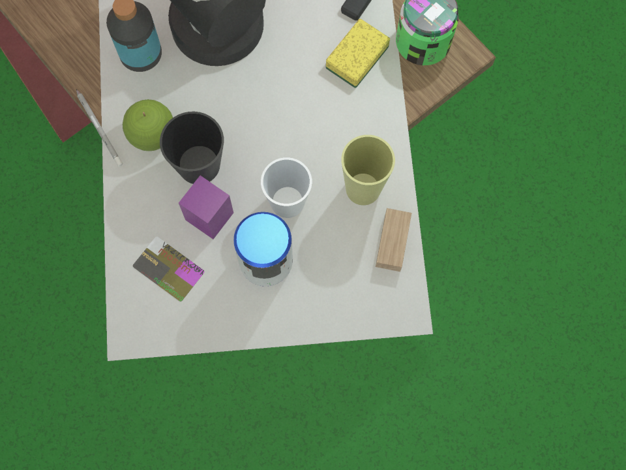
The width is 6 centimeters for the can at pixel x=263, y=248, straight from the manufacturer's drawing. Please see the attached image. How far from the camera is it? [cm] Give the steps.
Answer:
Physical size ≈ 6.0 cm (your figure)
Edge pixels: (236, 252), (291, 245)
Apparent size = √((291 - 236)² + (252 - 245)²) = 55 px
Focal length ≈ 960 px
Depth = focal length × physical size / apparent size = 960 × 6.0 / 55 = 104.7 cm
